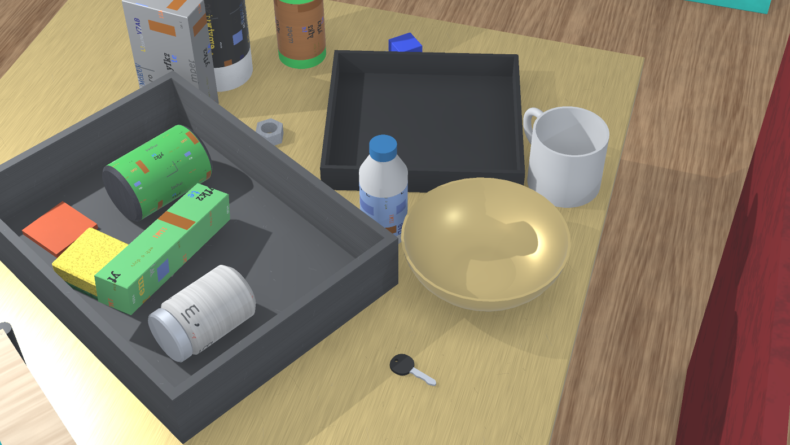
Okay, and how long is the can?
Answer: Approximately 0.12 m
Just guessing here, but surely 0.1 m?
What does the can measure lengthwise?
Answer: Approximately 0.12 m
